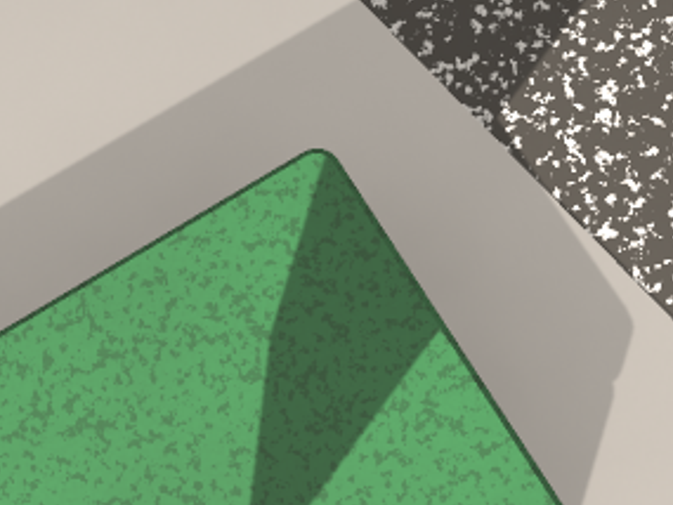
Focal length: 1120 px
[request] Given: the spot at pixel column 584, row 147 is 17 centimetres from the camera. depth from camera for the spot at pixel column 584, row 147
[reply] The spot at pixel column 584, row 147 is at a depth of 17 centimetres.
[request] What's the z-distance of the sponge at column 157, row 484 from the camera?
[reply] The z-distance from the camera to the sponge at column 157, row 484 is 13.3 centimetres.
